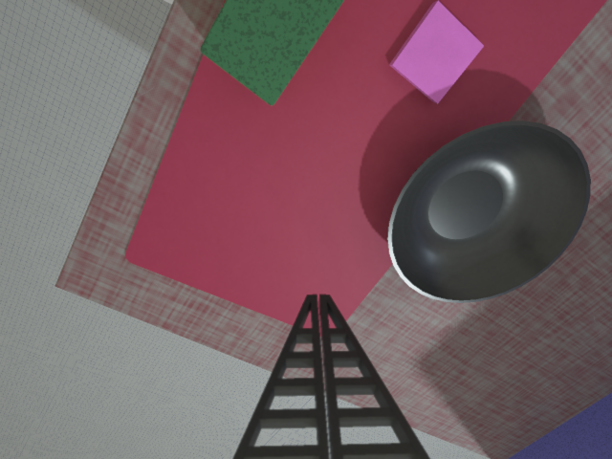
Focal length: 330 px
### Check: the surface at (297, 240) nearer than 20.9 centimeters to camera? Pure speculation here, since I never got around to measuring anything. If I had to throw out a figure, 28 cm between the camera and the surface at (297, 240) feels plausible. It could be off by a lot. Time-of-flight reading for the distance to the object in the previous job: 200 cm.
Nope

